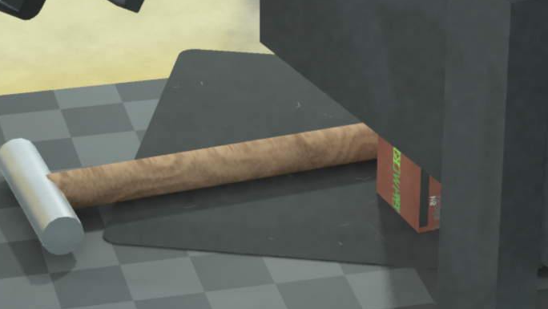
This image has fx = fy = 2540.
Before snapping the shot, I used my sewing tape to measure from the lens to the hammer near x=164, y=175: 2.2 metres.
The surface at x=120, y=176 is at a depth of 2.19 metres.
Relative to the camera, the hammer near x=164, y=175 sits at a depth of 2.2 metres.
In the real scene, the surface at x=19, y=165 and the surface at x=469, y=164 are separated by 0.56 metres, point to point.
